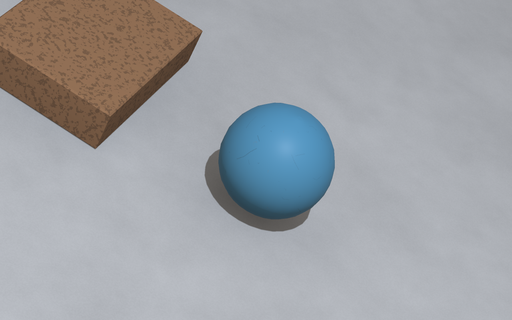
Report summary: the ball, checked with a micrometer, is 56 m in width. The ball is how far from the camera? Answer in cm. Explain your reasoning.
56 m can't be right, so I'll go by the picture.
True size ≈ 5.6 cm
Opposite edges: (218, 161), (334, 161)
Apparent size = 334 - 218 = 116 px
Focal length ≈ 1650 px
Distance from the camera = focal length * true size / apparent size = 1650 * 5.6 / 116 = 79.7 cm
